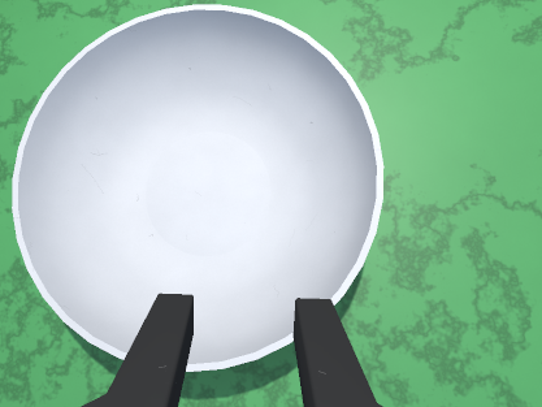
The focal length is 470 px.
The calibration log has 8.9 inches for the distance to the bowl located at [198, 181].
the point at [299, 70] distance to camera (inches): 8.2
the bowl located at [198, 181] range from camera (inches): 8.9
